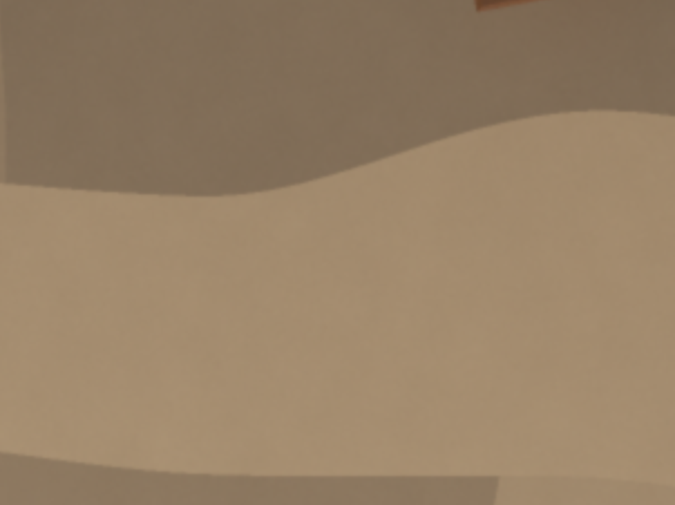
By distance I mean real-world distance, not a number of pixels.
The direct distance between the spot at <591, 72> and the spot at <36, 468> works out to 0.102 m.
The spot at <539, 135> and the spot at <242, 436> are 0.064 m apart.
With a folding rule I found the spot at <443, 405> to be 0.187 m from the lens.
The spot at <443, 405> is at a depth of 0.187 m.
